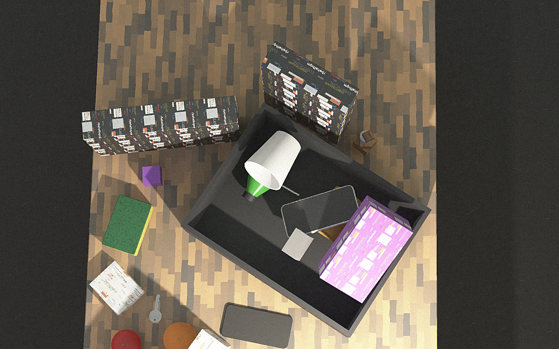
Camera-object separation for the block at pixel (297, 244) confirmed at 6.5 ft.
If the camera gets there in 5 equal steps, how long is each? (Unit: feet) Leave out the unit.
1.3

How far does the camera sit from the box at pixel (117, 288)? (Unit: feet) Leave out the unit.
6.8

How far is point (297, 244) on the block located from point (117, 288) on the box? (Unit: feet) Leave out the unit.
1.3

